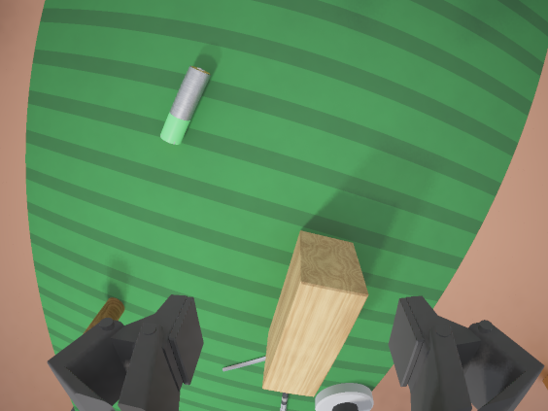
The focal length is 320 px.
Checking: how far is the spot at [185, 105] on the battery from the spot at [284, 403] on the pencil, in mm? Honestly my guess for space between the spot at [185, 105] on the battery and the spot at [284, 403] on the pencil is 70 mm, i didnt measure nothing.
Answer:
I get 434 mm.
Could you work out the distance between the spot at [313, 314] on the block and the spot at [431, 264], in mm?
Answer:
166 mm or so.
